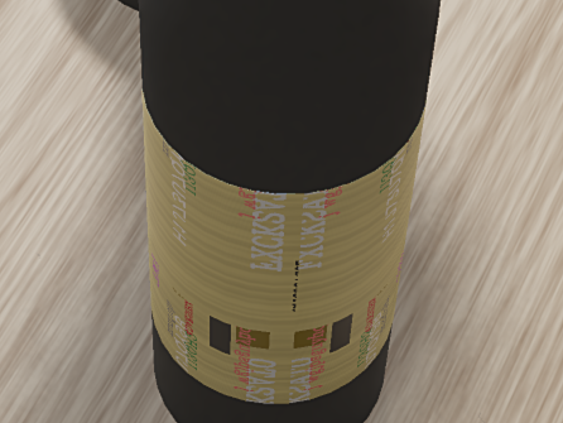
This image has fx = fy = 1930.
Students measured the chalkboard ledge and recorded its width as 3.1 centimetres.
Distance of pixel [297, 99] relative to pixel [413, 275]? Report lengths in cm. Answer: Around 20.6 centimetres.
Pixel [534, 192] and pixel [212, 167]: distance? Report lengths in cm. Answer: Around 21.6 centimetres.
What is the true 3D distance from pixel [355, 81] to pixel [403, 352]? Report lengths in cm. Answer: Around 19.6 centimetres.
